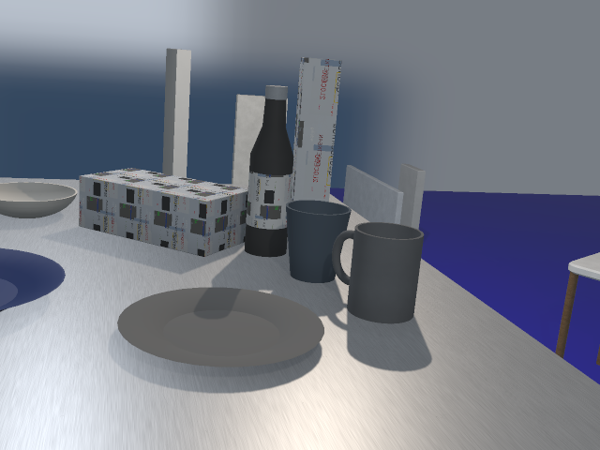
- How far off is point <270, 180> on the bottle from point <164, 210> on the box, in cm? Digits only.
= 15.3
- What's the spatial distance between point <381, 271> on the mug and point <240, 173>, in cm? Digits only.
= 339.4
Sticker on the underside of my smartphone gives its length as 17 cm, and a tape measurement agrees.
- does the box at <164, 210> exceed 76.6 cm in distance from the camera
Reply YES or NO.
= YES
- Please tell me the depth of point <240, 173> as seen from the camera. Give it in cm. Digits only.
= 406.8
